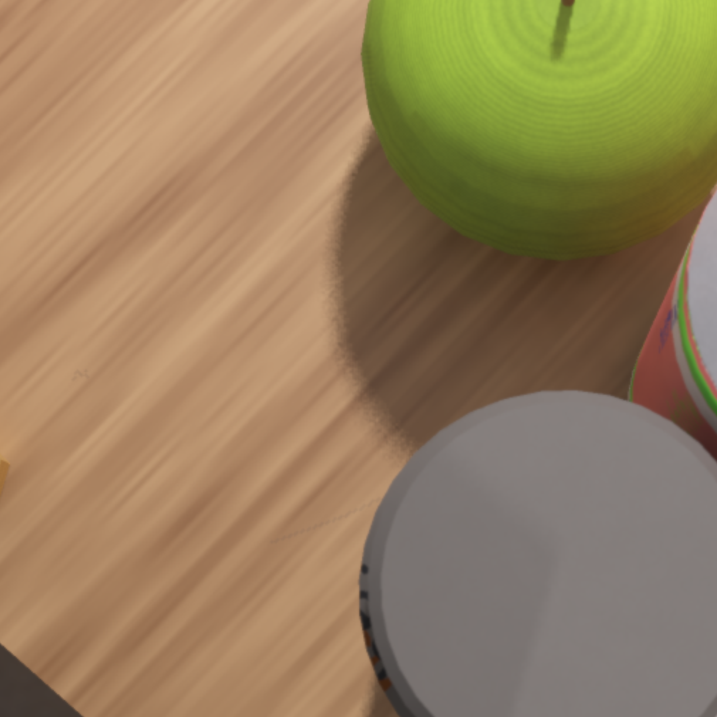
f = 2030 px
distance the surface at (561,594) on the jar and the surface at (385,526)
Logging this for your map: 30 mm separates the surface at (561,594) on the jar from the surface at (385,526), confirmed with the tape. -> 30 mm
